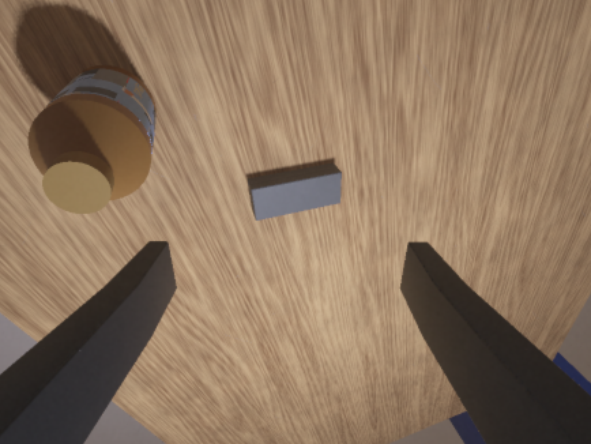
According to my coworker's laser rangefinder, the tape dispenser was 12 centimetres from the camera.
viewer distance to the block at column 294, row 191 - 34.9 centimetres
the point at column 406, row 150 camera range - 39.2 centimetres
